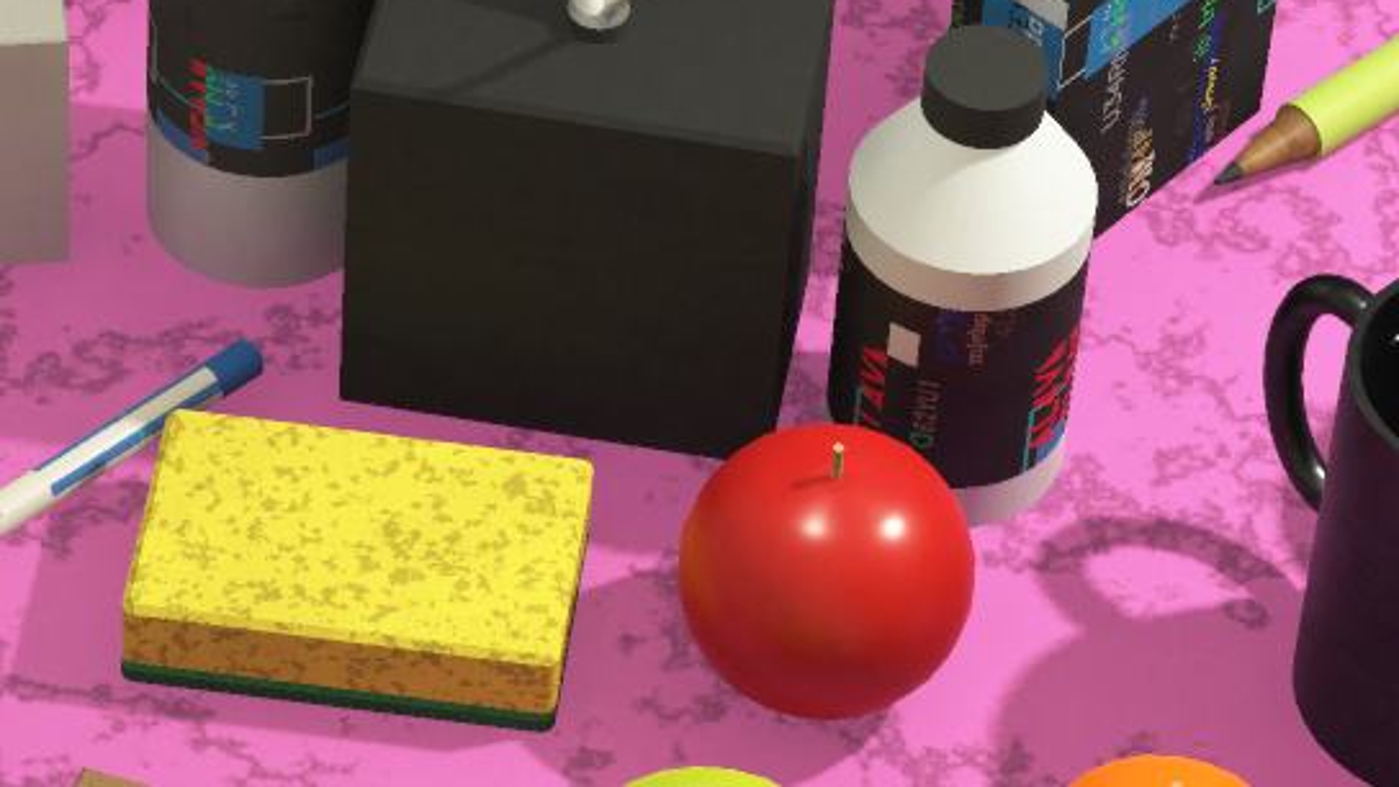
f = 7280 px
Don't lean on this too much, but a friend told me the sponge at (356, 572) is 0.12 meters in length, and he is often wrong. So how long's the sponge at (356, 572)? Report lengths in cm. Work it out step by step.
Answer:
Depth ~ 175.4 cm
Opposite edges: (137, 543), (576, 598)
Size in the image = sqrt((576 - 137)**2 + (598 - 543)**2) = 442 px
Actual size = depth * size in the image / focal length = 175.4 * 442 / 7280 = 10.6 cm
